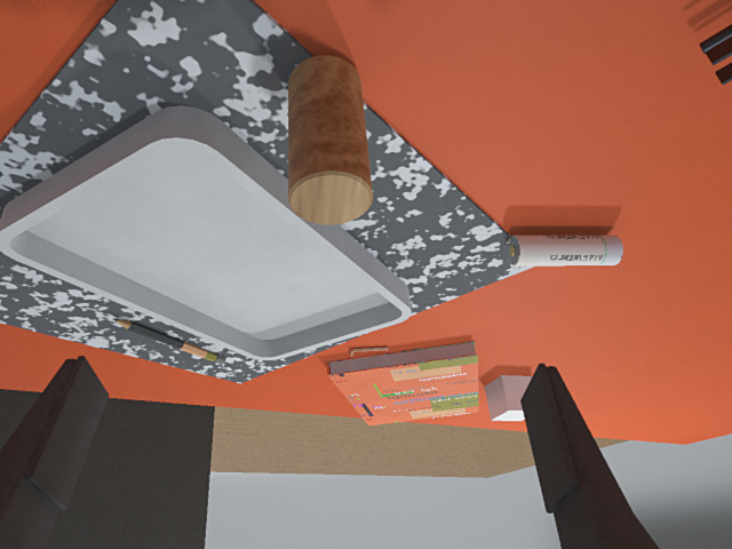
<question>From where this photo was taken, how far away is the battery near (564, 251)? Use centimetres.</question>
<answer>approximately 30.4 cm</answer>
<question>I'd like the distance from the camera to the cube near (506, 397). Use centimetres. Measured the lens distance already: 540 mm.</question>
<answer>54 cm</answer>
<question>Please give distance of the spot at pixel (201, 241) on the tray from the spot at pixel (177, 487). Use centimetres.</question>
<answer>approximately 153.8 cm</answer>
